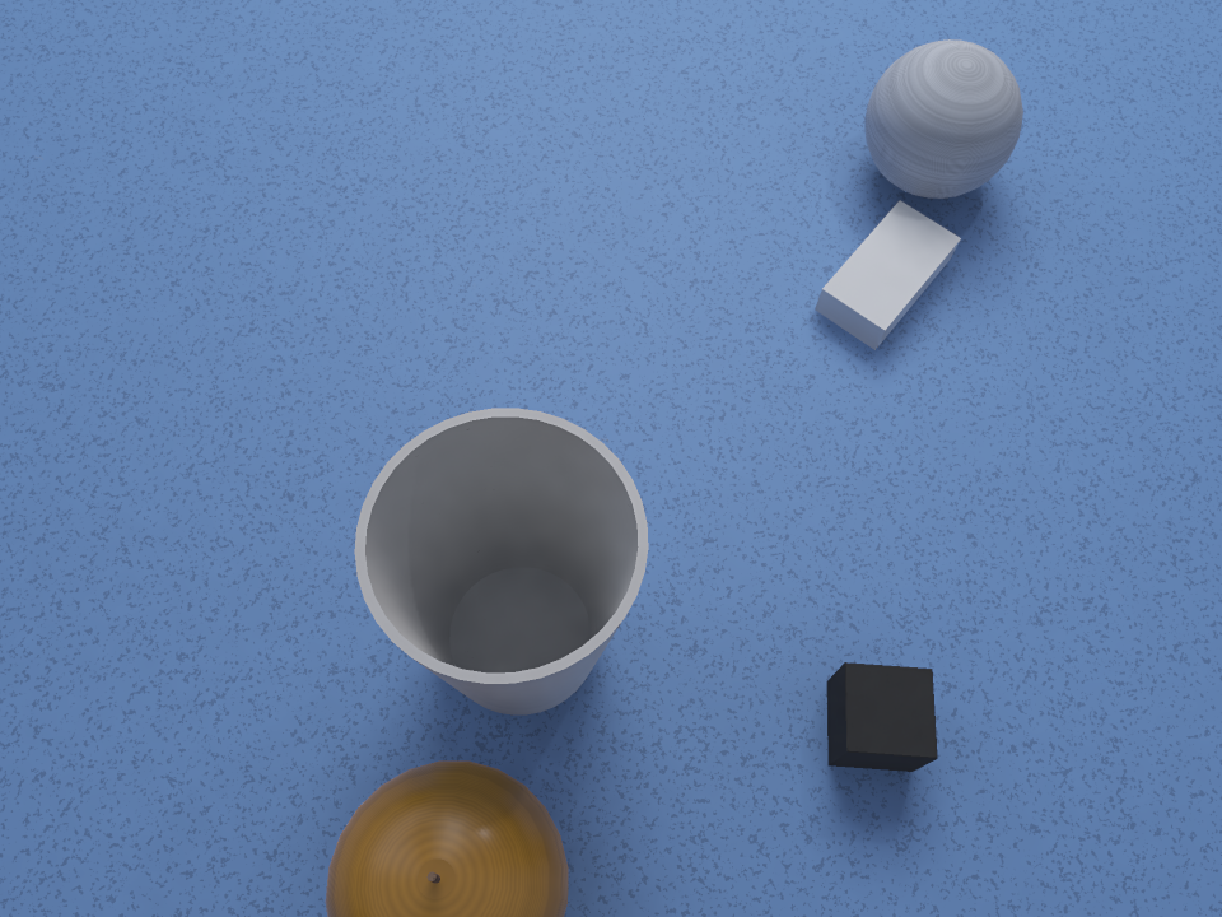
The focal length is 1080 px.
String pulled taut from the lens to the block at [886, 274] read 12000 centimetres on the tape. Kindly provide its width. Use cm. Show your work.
12000 centimetres can't be right, so I'll go by the picture.
Depth ≈ 46.4 cm
Endpoints: (857, 248), (917, 298)
Apparent span = √((917 - 857)² + (298 - 248)²) = 78 px
Real span = depth · apparent span / focal length = 46.4 · 78 / 1080 = 3.4 cm
